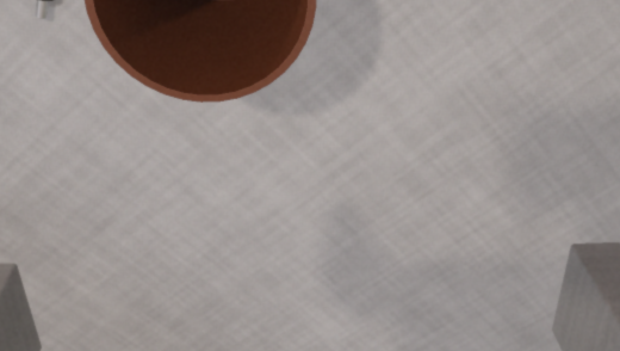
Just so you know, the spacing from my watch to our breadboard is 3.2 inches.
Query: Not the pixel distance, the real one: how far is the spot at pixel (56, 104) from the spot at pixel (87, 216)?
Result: I'd say 3 inches.
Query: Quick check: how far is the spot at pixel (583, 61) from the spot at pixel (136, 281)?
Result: Around 11.4 inches, point to point.
